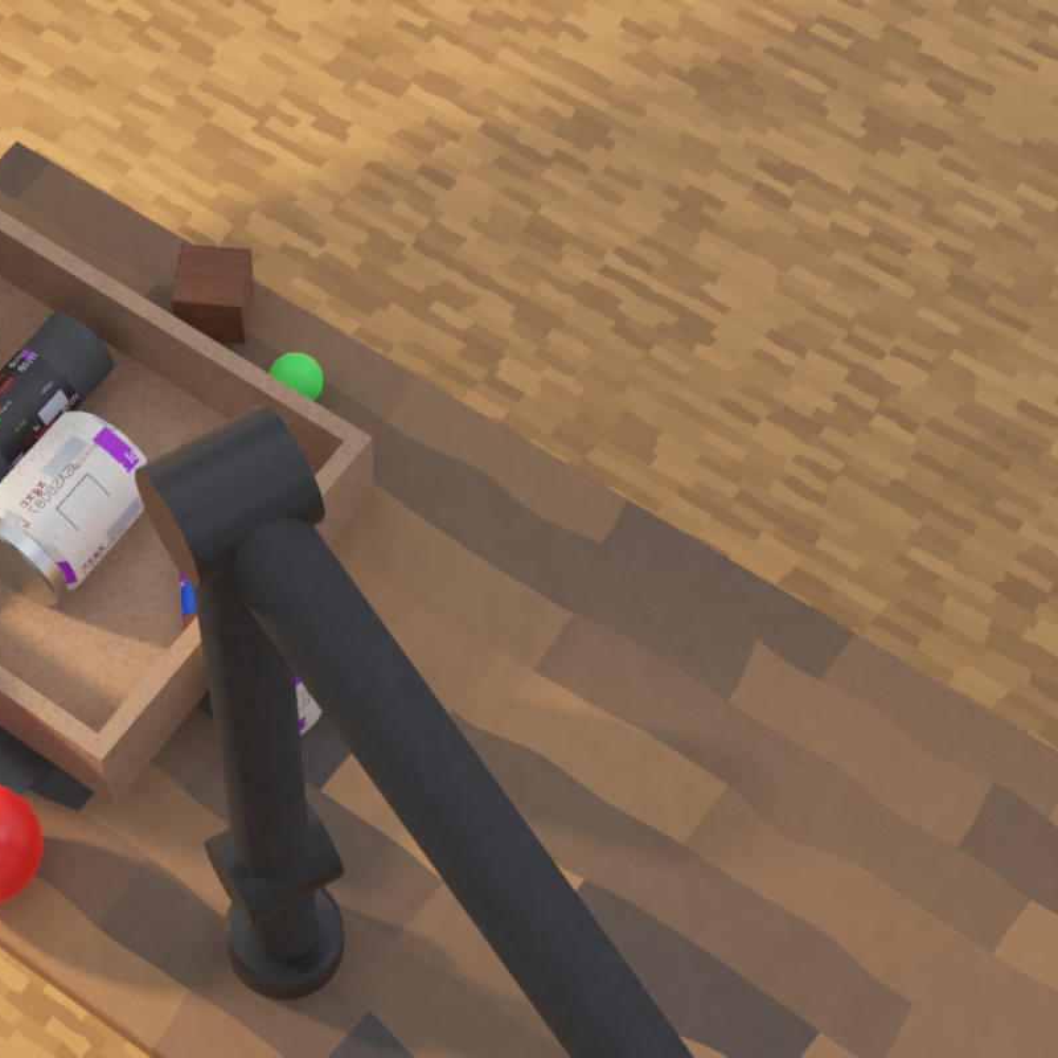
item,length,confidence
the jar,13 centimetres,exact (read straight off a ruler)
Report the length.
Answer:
13 centimetres.
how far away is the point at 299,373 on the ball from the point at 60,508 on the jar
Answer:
21 centimetres.
